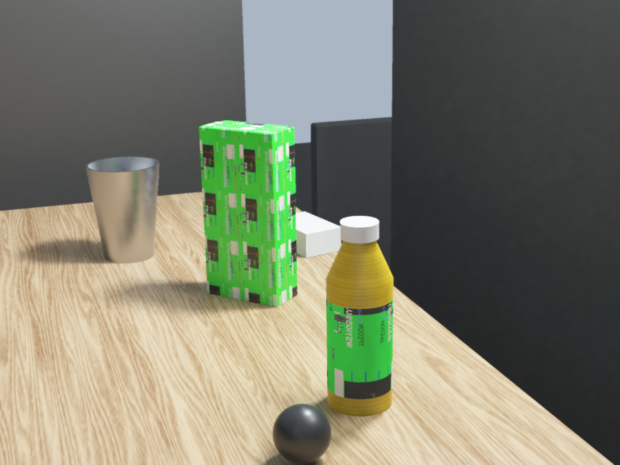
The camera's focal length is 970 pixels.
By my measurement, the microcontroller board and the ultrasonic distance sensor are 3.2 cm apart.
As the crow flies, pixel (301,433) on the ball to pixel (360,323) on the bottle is 10.7 cm.
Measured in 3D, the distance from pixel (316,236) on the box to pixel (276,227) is 18.1 cm.
